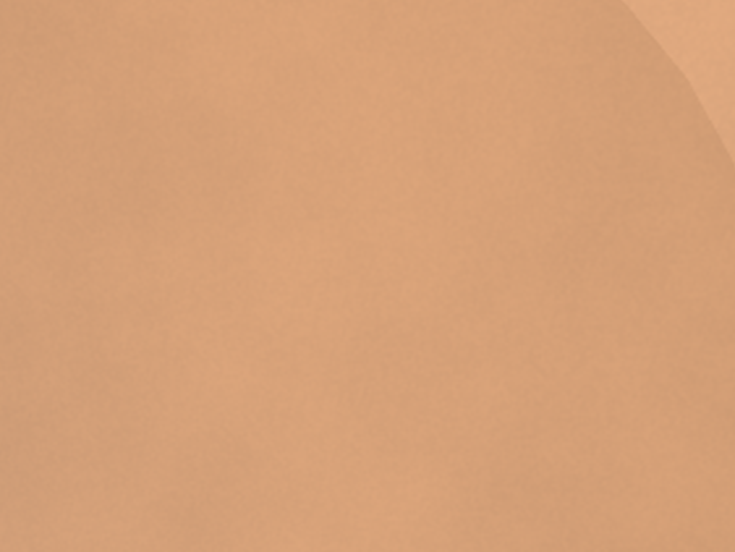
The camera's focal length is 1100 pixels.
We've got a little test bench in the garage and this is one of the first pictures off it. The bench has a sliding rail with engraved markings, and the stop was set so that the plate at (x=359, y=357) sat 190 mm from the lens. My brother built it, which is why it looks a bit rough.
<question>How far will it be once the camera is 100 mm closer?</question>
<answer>90 mm.</answer>
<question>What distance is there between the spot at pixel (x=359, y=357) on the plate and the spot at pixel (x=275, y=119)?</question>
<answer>43 mm.</answer>
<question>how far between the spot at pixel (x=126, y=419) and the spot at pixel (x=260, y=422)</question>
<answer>25 mm.</answer>
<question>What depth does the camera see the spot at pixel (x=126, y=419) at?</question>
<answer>197 mm.</answer>
